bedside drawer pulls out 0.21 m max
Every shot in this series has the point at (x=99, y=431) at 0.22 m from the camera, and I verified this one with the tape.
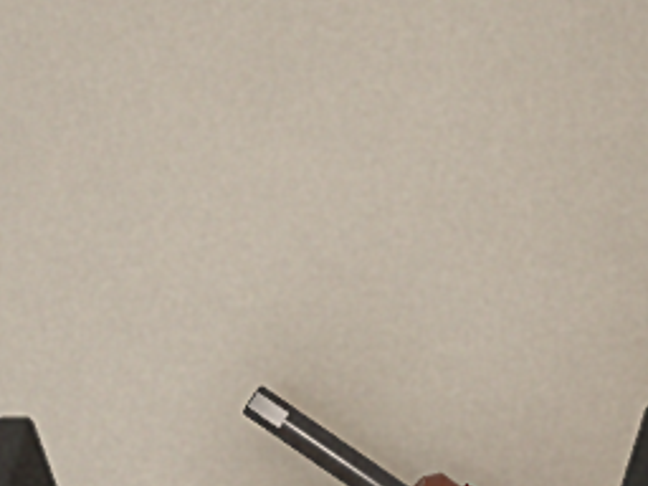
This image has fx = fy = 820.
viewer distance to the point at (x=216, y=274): 0.23 m
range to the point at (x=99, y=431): 0.22 m
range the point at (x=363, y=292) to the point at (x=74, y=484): 0.09 m
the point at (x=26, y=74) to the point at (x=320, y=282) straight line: 0.11 m
